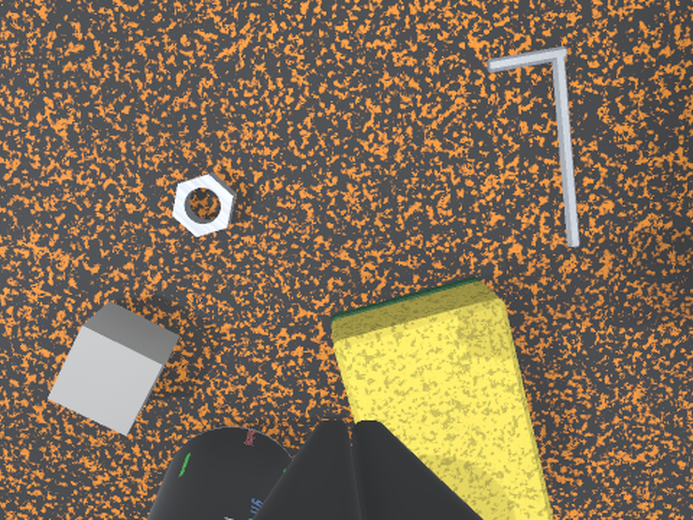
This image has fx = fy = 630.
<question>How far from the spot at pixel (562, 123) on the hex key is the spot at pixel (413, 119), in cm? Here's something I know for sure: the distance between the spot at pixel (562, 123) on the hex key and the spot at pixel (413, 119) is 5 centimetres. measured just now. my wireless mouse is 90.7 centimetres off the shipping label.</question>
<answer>5</answer>
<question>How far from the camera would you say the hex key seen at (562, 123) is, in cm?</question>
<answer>22.1</answer>
